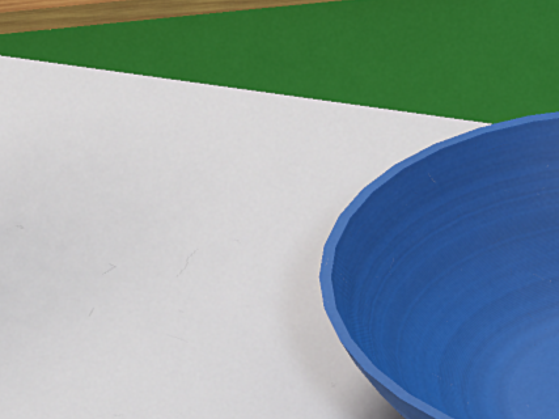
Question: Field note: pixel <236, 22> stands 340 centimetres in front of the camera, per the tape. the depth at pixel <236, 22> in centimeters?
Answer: 340 cm

